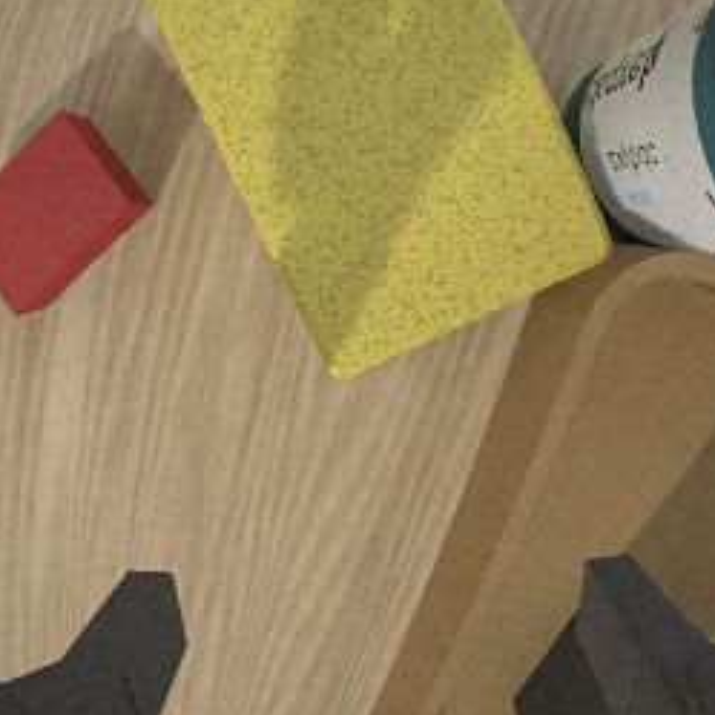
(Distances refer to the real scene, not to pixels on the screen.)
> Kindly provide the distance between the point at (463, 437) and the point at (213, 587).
7.7 cm.
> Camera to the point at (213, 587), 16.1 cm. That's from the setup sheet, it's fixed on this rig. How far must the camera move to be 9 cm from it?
7.1 cm.
